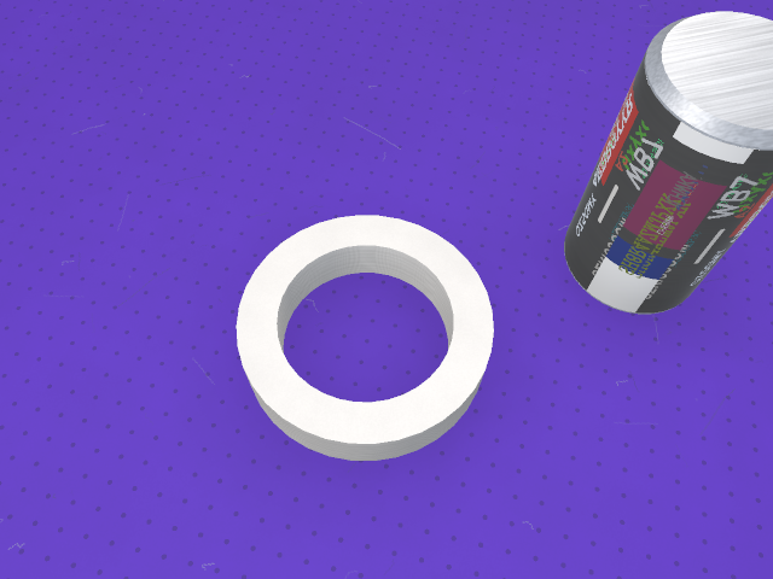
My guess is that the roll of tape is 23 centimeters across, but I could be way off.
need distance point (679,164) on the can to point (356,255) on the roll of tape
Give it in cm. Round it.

Around 14 centimeters, point to point.

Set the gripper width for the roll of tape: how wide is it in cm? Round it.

I'd say 11 centimeters.

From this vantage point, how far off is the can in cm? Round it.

The can sits about 23 centimeters away.

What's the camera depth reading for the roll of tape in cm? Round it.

I'd estimate 31 centimeters.

